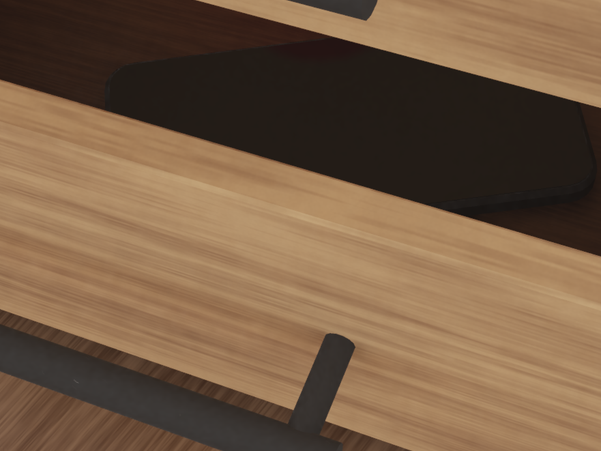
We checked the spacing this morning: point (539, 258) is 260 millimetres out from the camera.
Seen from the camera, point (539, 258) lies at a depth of 260 millimetres.
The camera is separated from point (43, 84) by 428 millimetres.
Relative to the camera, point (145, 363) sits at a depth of 394 millimetres.
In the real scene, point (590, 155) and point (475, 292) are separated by 138 millimetres, point to point.
